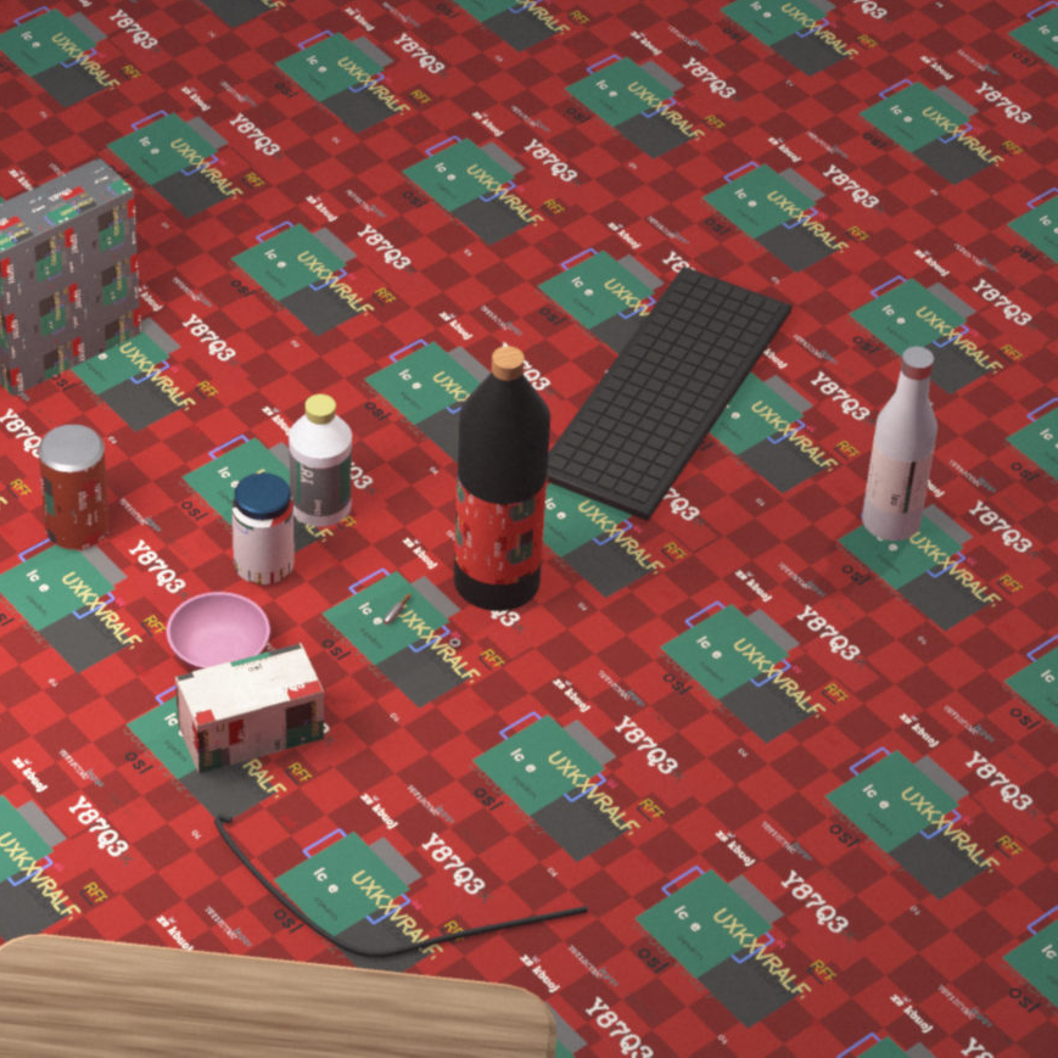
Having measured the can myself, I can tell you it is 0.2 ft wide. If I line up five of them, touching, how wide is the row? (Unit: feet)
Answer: 1 ft
